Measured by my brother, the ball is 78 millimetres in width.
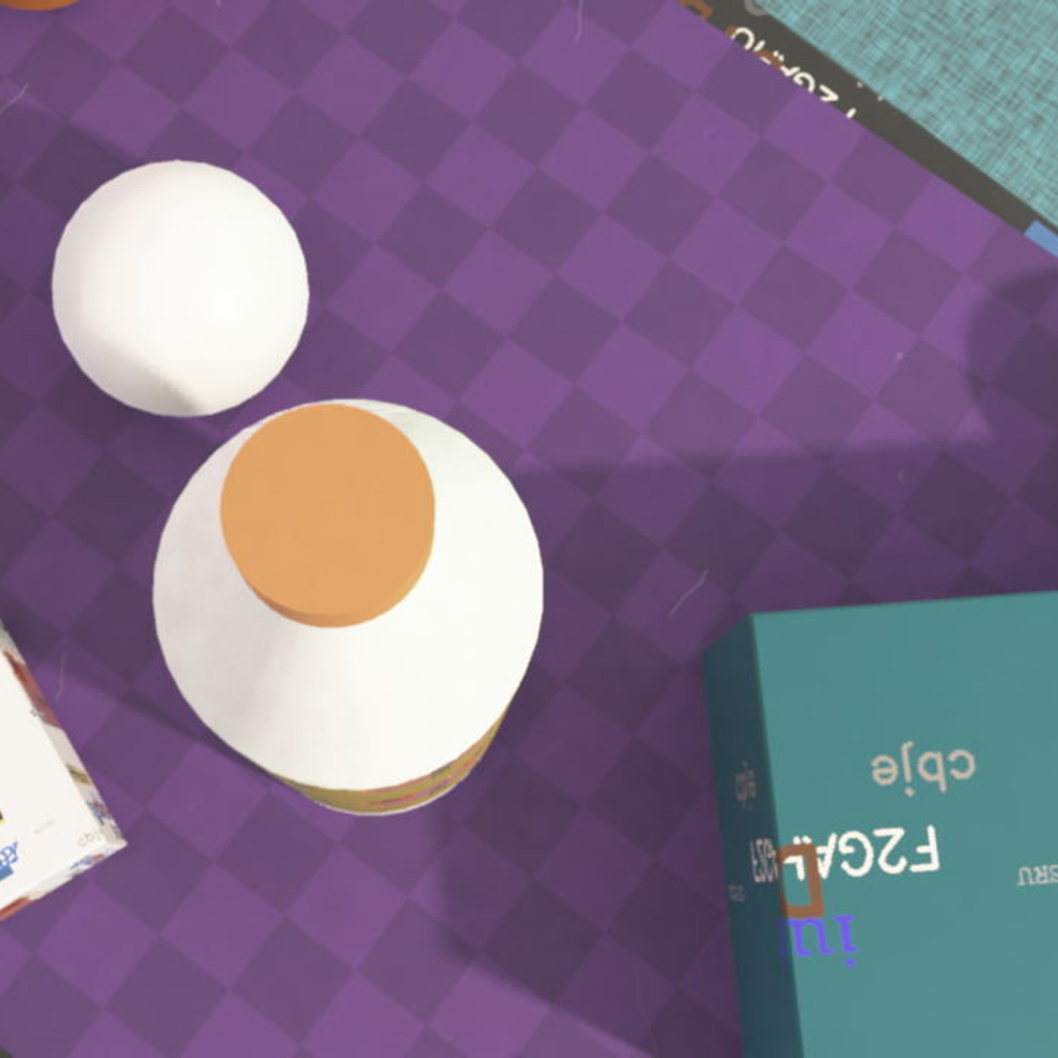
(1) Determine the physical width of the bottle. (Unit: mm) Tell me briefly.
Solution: 85 millimetres wide.
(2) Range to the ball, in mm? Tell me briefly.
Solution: It's 502 millimetres away.
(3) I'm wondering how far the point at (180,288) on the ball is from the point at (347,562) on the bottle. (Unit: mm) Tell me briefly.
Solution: I get 232 millimetres.
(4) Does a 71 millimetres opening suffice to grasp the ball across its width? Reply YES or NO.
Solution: NO.
